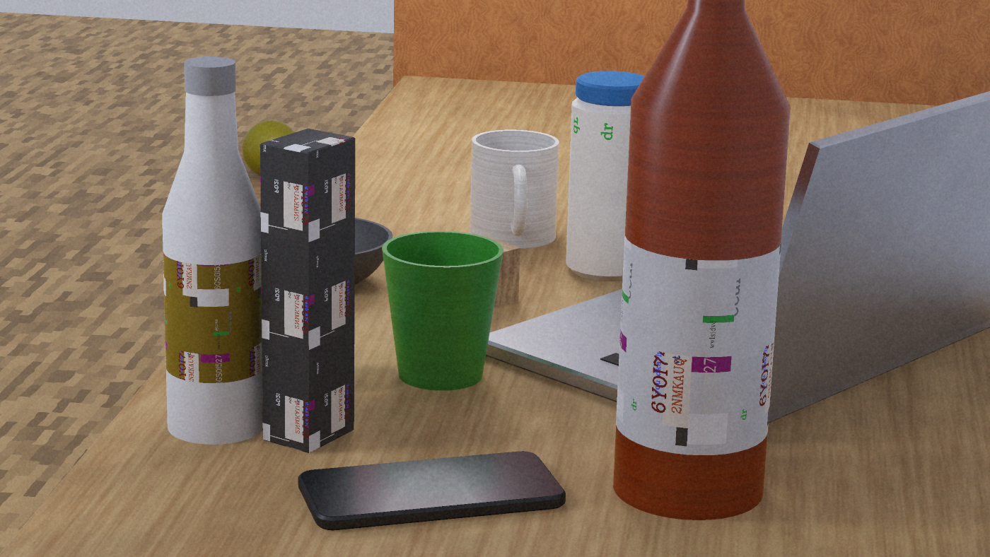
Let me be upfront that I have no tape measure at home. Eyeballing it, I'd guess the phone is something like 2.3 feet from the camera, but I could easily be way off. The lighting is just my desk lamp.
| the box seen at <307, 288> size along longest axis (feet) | 0.6 |
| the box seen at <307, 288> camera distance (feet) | 4.1 |
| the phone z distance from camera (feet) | 4 |
